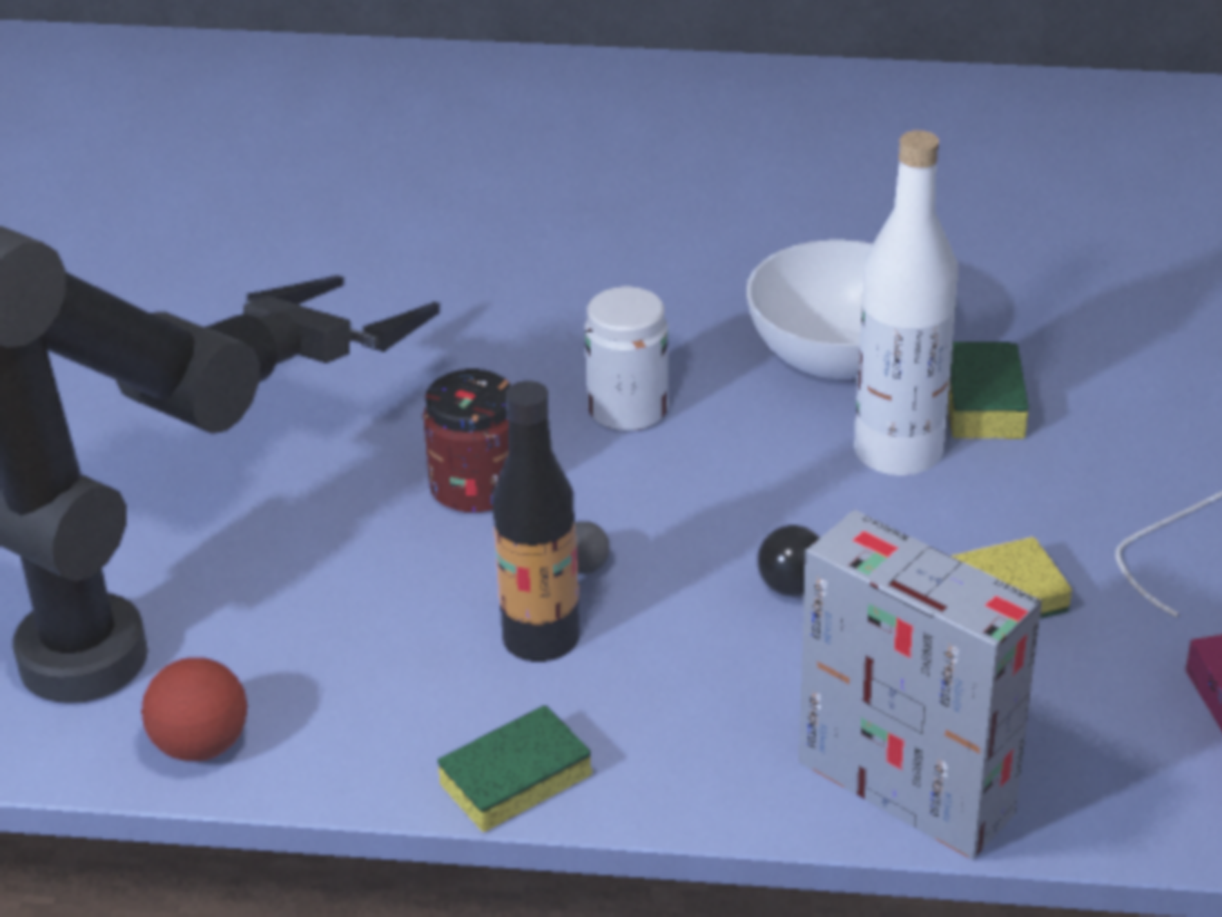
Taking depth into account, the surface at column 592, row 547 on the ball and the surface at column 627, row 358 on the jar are 0.6 ft apart.
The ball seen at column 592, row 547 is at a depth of 5.6 ft.
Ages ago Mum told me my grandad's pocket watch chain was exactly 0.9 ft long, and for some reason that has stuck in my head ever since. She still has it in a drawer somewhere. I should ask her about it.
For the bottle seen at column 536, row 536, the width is 0.2 ft.
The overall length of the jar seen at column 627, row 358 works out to 0.4 ft.
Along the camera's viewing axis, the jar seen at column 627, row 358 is 6 ft out.
